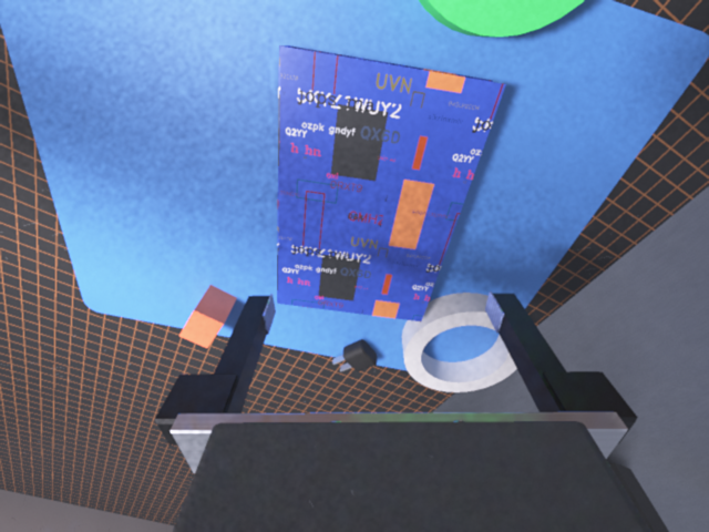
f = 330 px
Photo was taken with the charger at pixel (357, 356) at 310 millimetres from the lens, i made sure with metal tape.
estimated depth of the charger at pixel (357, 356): 310 millimetres
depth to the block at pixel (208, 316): 264 millimetres
